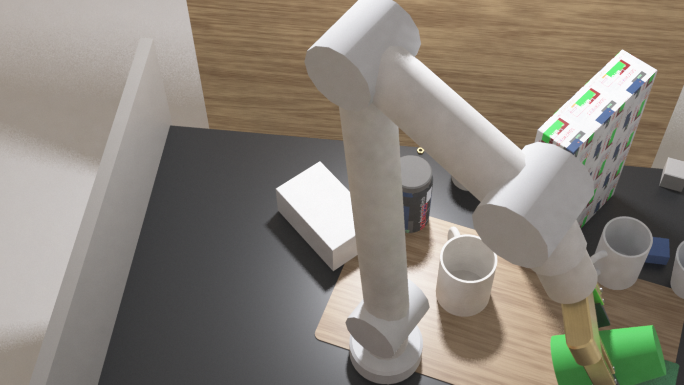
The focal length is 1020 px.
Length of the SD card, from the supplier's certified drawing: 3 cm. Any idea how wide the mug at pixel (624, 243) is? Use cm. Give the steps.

Distance ~ 146.8 cm
Edges: (598, 243), (643, 263)
Span in the image = sqrt((643 - 598)**2 + (263 - 243)**2) = 49 px
Actual span = distance * span in the image / focal length = 146.8 * 49 / 1020 = 7.1 cm
